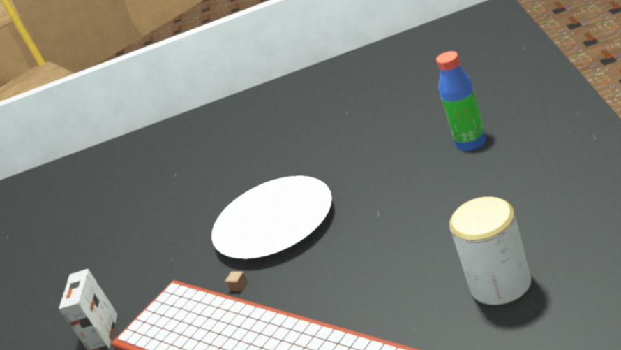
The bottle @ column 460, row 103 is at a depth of 1.246 m.
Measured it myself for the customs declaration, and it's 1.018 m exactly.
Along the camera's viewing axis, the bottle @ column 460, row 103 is 1.018 m out.
